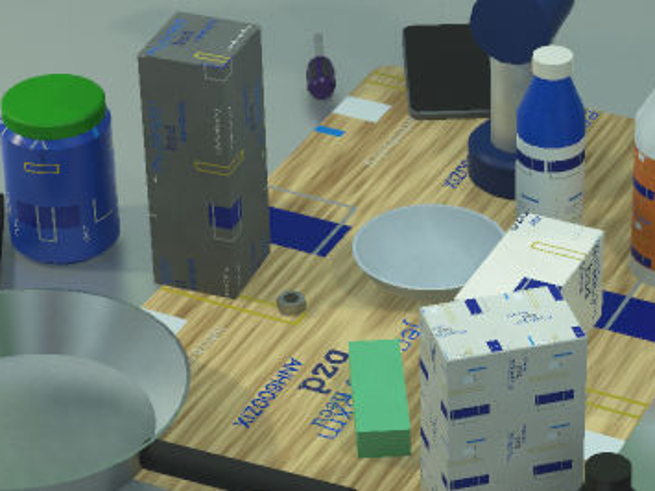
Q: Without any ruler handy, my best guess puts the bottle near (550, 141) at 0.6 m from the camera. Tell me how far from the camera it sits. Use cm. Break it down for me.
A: Actual size ≈ 5.0 cm
Endpoints: (517, 134), (583, 135)
Apparent size = sqrt((583 - 517)^2 + (135 - 134)^2) = 66 px
Focal length ≈ 2650 px
Depth = focal length * actual size / apparent size = 2650 * 5.0 / 66 = 200.8 cm
